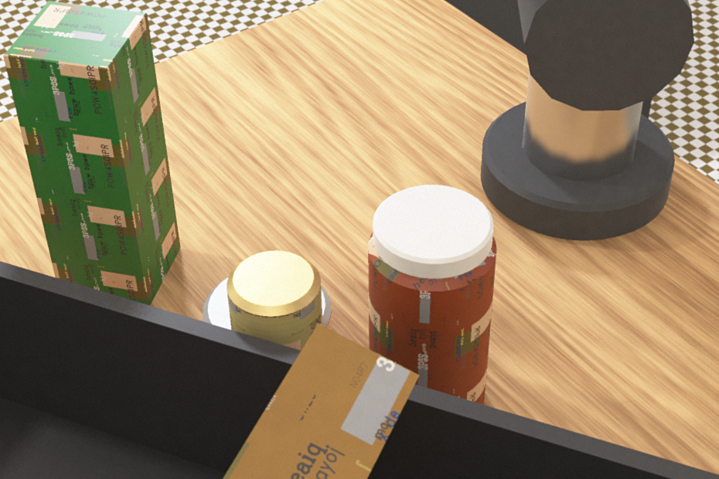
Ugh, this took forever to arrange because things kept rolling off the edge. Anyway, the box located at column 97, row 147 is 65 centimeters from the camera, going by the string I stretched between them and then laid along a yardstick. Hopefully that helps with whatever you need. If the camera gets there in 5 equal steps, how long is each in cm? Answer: 13 centimeters
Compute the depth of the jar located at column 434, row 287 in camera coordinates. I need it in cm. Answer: 57.5 centimeters
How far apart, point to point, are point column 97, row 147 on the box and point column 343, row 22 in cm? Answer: 34.6 centimeters
